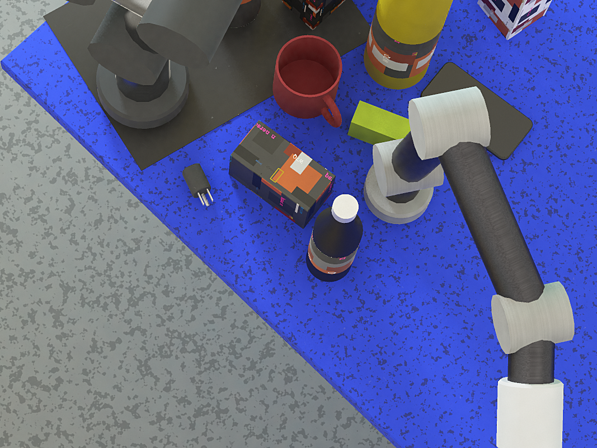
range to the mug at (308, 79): 2.28 metres
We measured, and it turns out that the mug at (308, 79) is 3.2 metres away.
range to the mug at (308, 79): 3.2 metres
